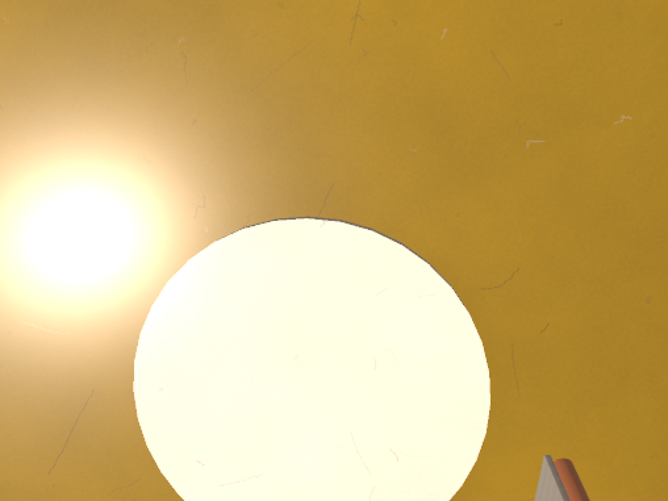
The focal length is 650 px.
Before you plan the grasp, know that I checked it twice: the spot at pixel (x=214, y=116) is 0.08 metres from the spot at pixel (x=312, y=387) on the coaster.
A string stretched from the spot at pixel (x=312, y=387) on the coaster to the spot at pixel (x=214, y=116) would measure 0.08 metres.
